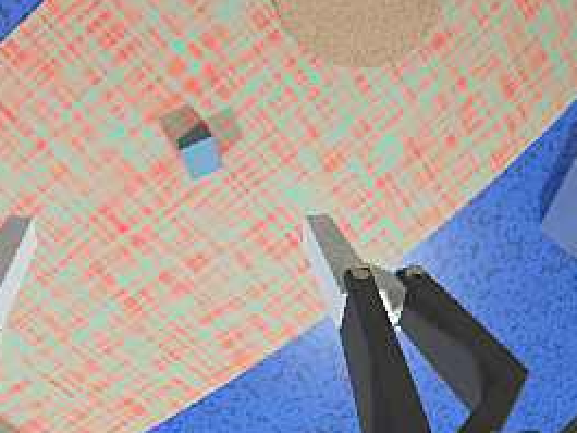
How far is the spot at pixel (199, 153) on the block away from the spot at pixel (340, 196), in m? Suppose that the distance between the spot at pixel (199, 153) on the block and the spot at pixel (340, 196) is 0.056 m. 0.056 m, as you mentioned.
